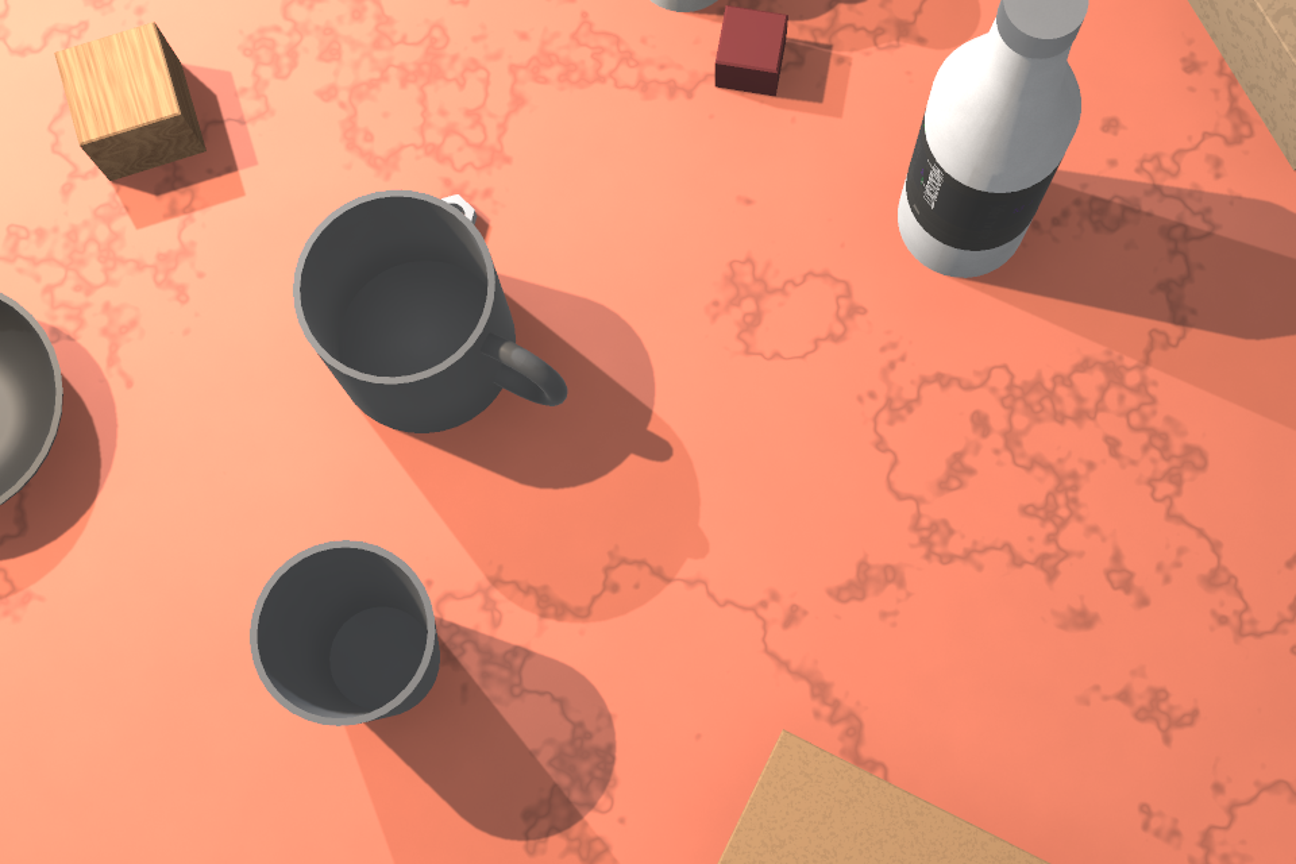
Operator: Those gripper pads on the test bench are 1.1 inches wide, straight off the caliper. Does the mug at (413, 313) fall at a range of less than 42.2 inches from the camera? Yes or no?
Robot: Yes
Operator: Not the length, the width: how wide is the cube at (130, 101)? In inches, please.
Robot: ~2.2 inches
